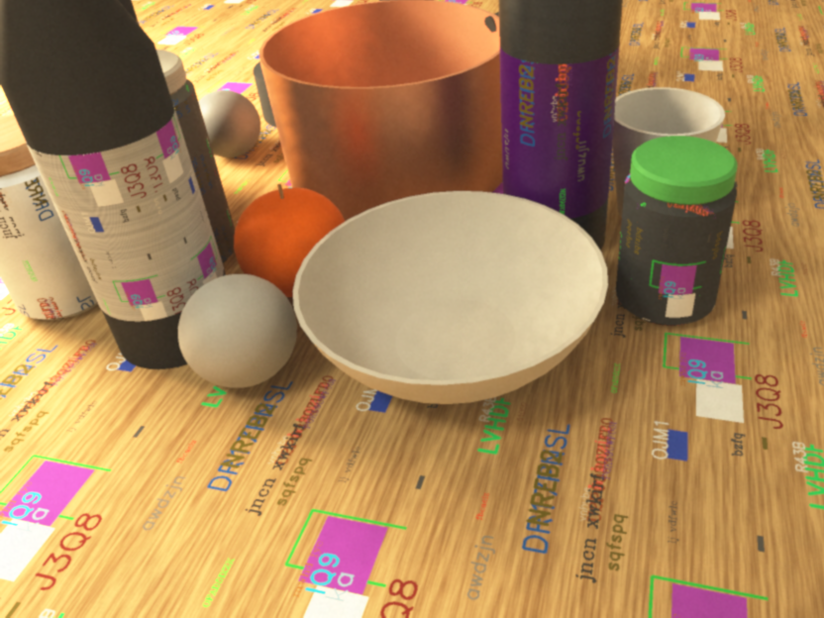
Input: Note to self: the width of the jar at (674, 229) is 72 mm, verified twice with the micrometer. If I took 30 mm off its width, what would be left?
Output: 42 mm
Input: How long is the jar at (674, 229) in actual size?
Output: 135 mm
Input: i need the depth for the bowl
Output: 576 mm
